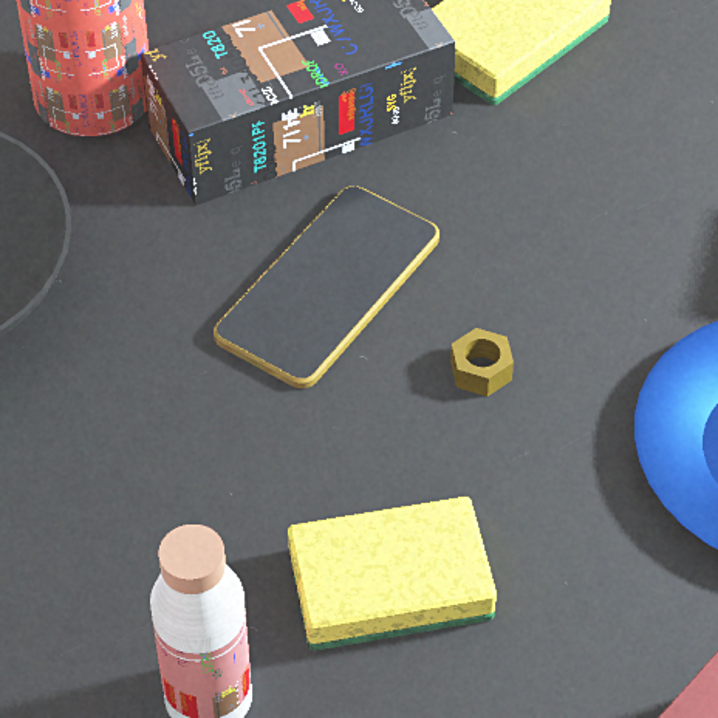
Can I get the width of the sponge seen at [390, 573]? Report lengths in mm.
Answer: 66 mm
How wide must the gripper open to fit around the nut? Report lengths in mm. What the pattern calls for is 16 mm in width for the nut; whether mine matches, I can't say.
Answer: 35 mm
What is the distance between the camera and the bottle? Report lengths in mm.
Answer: 979 mm
